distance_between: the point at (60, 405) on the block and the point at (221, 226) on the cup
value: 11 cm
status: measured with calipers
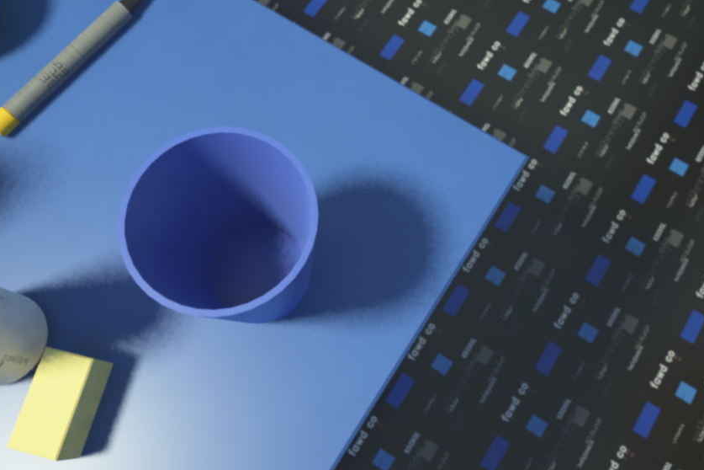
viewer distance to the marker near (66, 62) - 35 cm
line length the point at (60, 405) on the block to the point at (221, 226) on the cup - 11 cm
